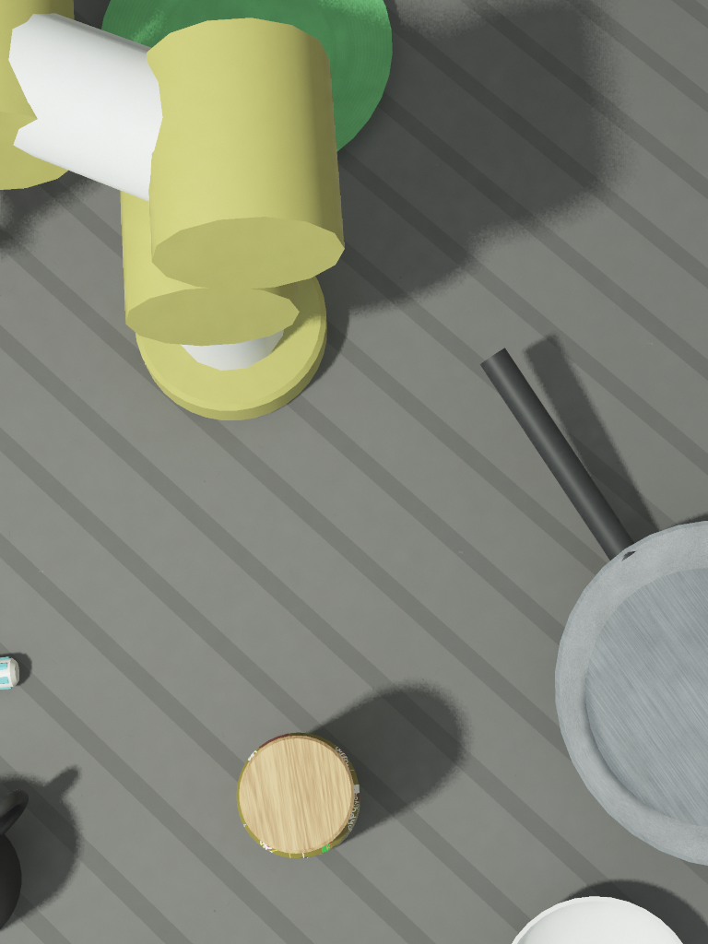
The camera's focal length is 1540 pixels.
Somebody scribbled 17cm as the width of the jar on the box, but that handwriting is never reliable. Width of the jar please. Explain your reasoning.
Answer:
Distance: about 97.3 cm
Endpoints: (236, 795), (359, 795)
Span in pixels = 359 - 236 = 123 px
Physical span = distance * span in pixels / focal length = 97.3 * 123 / 1540 = 7.8 cm
